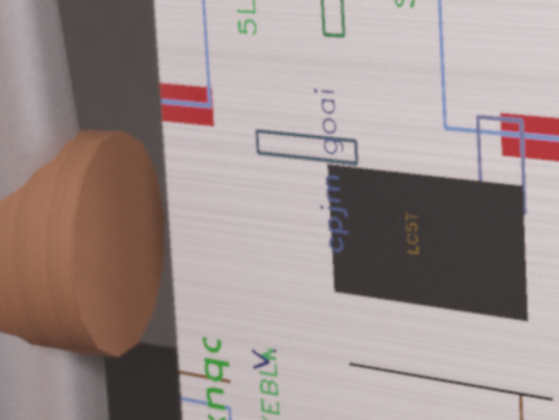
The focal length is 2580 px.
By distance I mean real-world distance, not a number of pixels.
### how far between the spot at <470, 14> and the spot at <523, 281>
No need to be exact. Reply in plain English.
8 cm

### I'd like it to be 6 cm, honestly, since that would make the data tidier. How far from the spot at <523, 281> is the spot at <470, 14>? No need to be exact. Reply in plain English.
approx 8 cm

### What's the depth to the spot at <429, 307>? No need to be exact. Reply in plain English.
It's 83 cm away.

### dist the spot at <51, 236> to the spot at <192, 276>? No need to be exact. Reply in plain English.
5 cm or so.

